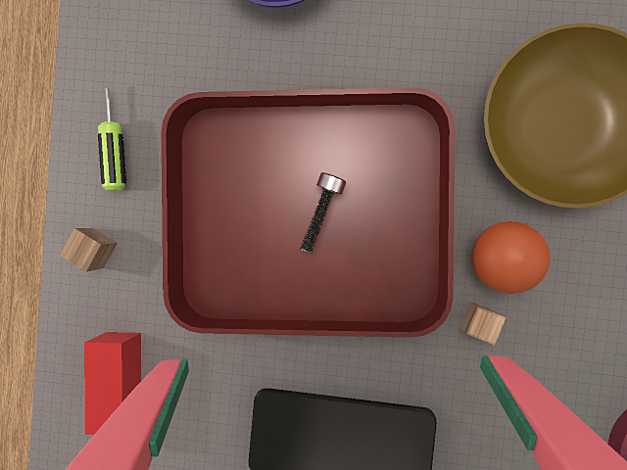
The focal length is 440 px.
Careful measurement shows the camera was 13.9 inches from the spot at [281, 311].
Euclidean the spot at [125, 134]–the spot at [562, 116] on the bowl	13.4 inches.
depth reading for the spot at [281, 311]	13.9 inches.
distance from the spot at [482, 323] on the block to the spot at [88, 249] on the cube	11.8 inches.
